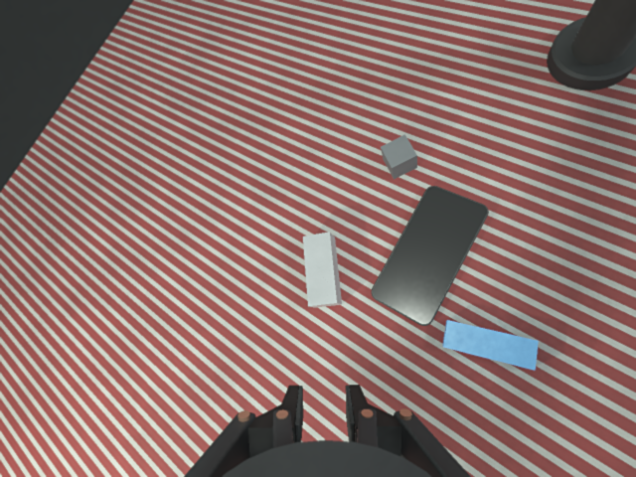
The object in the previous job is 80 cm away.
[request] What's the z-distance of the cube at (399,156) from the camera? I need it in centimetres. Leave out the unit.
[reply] 40.1
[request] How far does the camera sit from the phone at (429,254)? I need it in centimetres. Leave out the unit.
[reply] 38.6
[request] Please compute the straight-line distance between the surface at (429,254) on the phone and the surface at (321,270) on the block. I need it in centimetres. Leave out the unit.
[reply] 12.8
